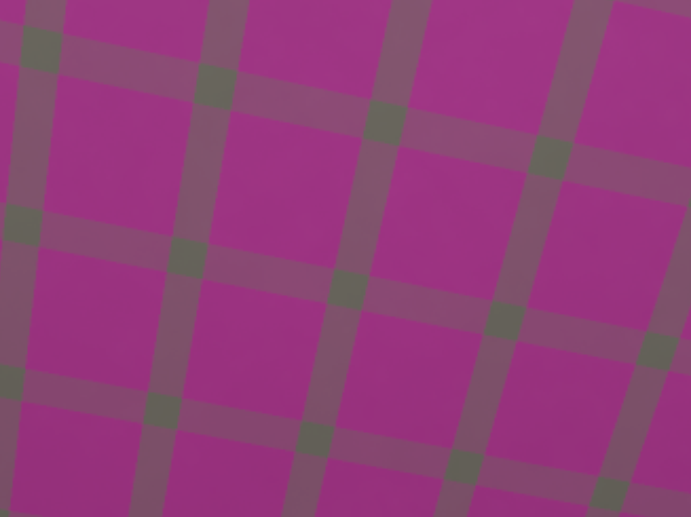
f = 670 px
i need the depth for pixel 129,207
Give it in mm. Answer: Around 118 millimetres.
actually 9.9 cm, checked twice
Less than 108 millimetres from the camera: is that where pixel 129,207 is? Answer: Yes.
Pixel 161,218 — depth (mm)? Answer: Around 100 millimetres.
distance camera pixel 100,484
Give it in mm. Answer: Around 103 millimetres.
